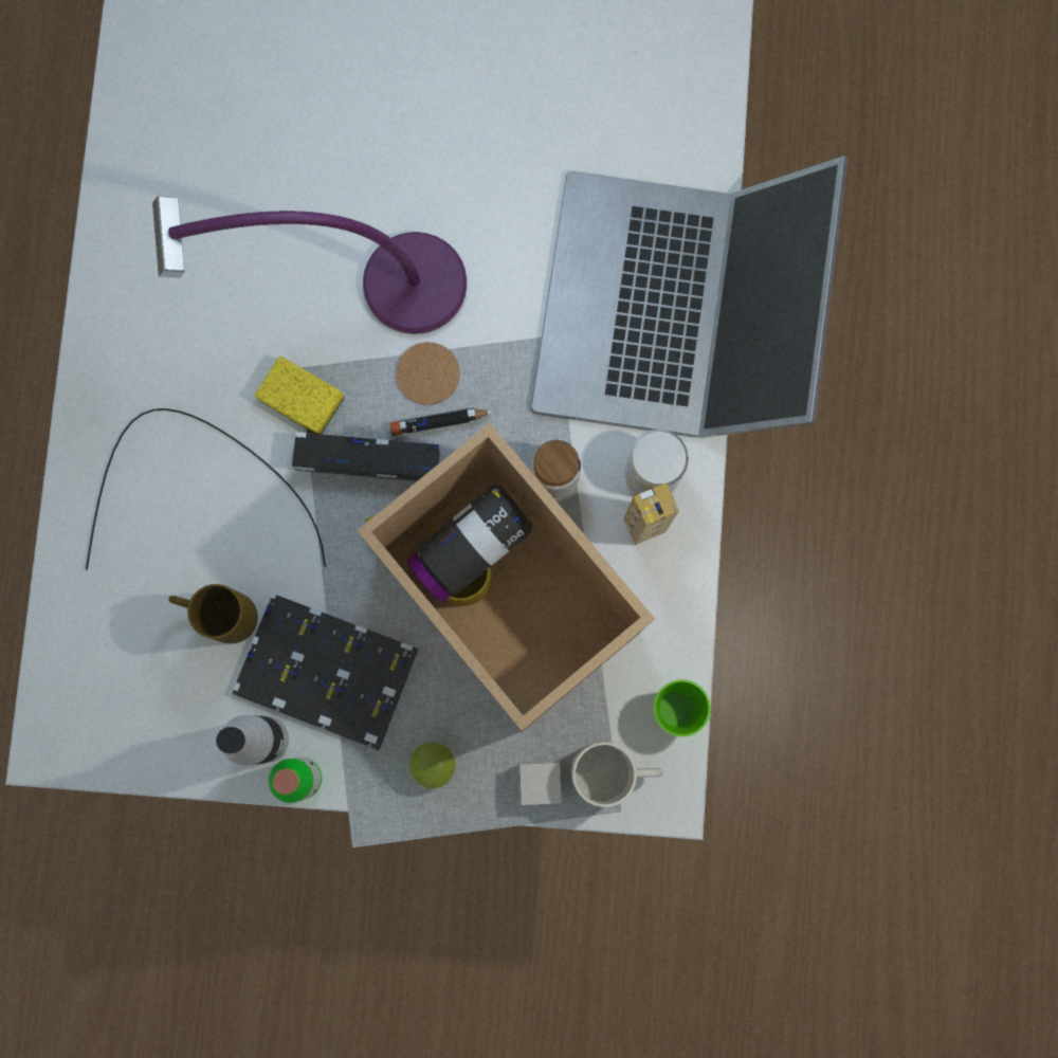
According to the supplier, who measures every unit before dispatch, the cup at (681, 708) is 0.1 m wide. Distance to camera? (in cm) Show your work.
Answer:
Physical size ≈ 10.0 cm (from the question)
Edges: (662, 687), (702, 728)
Size in the image = √((702 − 662)² + (728 − 687)²) = 57 px
Focal length ≈ 1470 px
Depth = focal length × physical size / size in the image = 1470 × 10.0 / 57 = 257.9 cm
